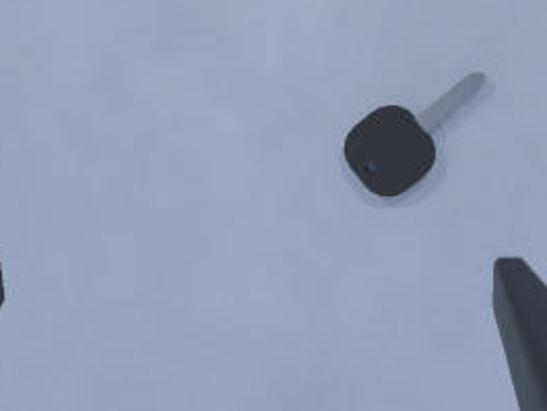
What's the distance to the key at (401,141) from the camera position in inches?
9.9 in

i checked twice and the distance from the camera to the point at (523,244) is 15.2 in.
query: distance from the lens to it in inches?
15.2 in

